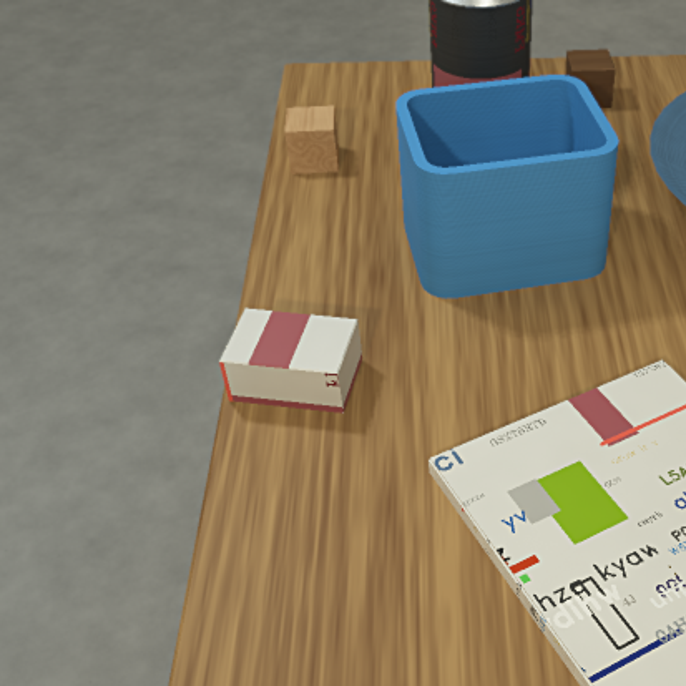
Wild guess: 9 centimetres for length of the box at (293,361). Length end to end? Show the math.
Depth ≈ 53.2 cm
Opposite edges: (222, 352), (358, 367)
Size in the image = √((358 − 222)² + (367 − 352)²) = 137 px
Focal length ≈ 1010 px
Actual size = depth × size in the image / focal length = 53.2 × 137 / 1010 = 7.2 cm
